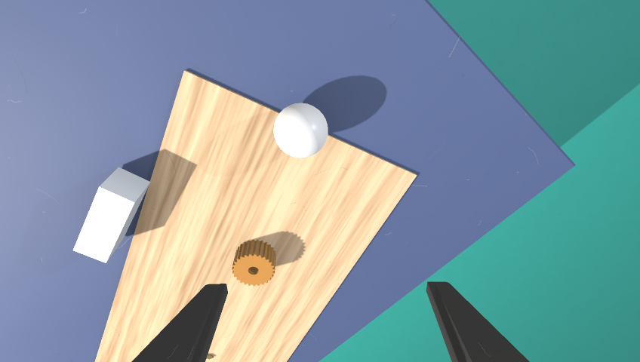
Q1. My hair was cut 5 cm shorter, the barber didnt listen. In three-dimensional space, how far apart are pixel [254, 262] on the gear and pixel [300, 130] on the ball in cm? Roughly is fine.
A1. Approx. 15 cm.

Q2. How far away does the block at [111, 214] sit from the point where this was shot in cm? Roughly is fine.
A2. Approx. 30 cm.

